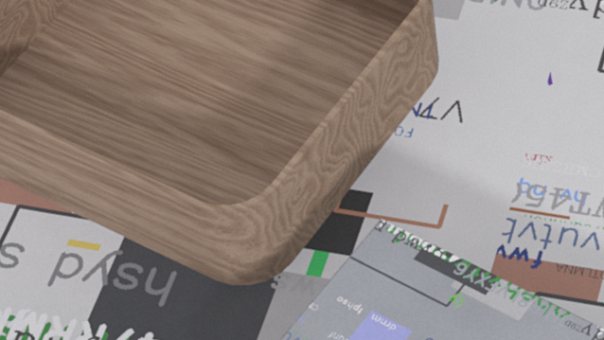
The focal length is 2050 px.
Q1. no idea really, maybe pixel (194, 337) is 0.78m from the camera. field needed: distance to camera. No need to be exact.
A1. approx. 0.62m

